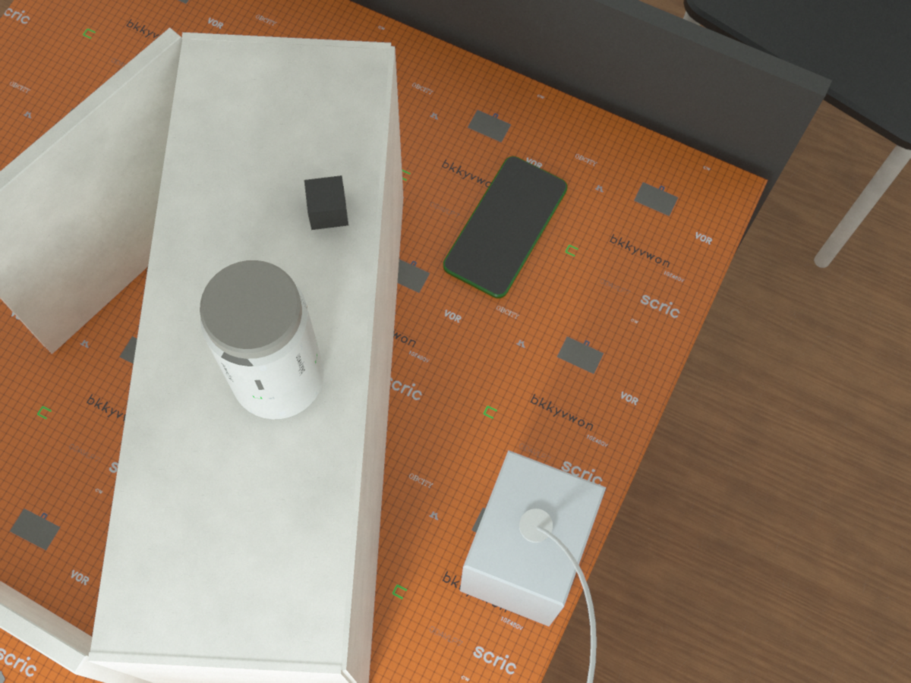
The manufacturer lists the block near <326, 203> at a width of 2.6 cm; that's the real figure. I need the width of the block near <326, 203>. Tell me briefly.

2.6 cm wide.

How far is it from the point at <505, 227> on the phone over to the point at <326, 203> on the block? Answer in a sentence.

I get 32.1 cm.

